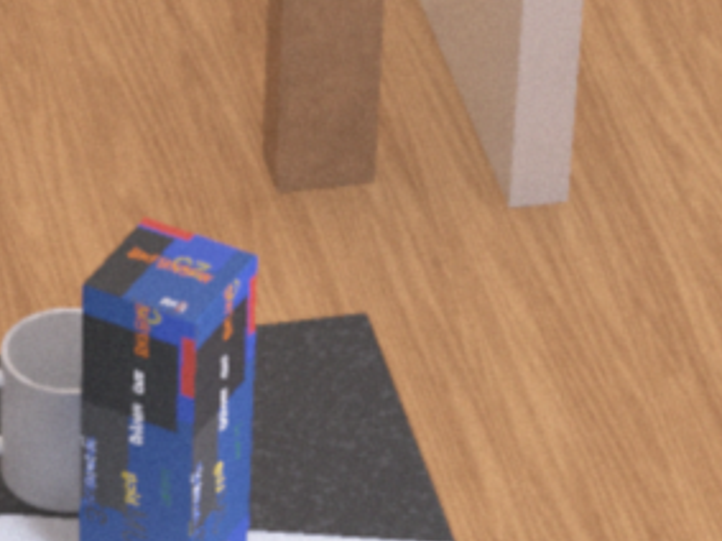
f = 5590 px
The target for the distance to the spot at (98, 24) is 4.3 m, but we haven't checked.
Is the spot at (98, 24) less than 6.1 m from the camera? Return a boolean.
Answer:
True
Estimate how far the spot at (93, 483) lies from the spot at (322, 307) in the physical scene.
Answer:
1.65 m
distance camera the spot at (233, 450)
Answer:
2.95 m
